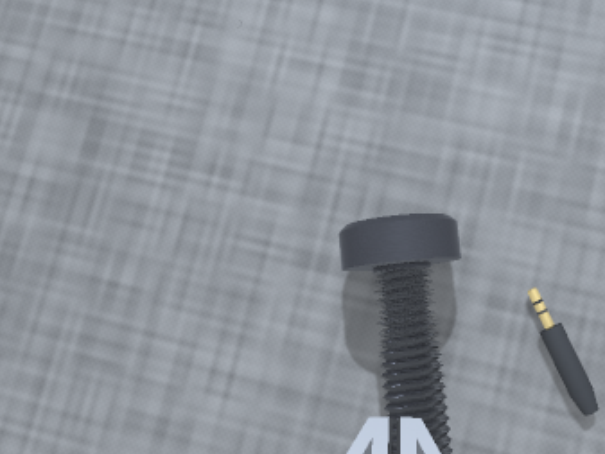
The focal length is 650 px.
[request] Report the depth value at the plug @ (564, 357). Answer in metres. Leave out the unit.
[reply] 0.198
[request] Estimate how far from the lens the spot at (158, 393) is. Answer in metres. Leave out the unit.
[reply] 0.237
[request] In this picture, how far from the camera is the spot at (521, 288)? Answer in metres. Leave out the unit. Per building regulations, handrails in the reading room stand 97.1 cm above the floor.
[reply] 0.211
